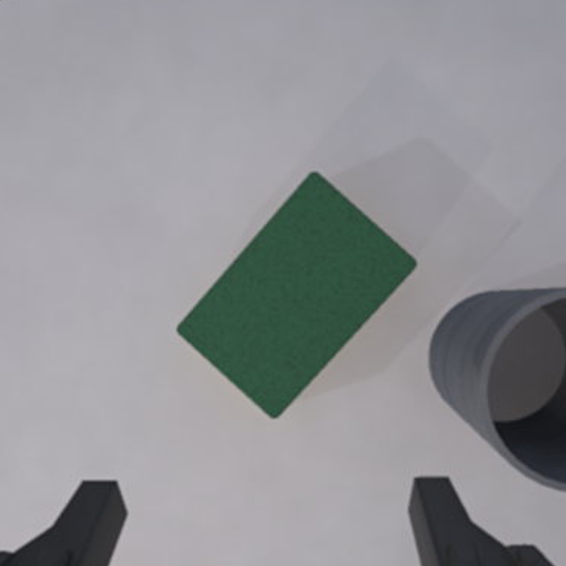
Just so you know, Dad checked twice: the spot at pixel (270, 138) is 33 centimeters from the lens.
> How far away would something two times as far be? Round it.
66 centimeters.
